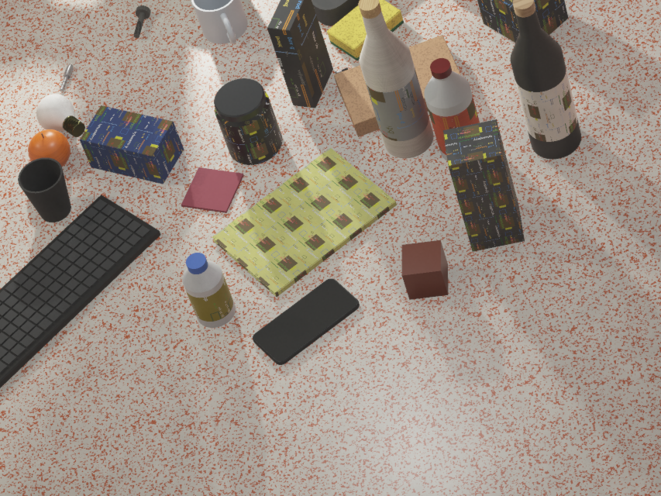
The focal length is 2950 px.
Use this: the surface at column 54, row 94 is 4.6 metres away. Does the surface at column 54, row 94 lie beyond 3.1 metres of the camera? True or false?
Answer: true
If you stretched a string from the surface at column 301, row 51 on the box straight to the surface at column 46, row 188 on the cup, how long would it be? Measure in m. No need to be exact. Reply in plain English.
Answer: It comes to 0.4 metres.
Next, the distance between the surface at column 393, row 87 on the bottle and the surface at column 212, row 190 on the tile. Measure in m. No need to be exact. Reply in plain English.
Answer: It comes to 0.3 metres.
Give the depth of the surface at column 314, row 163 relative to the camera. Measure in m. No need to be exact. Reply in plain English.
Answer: The depth is 4.5 metres.
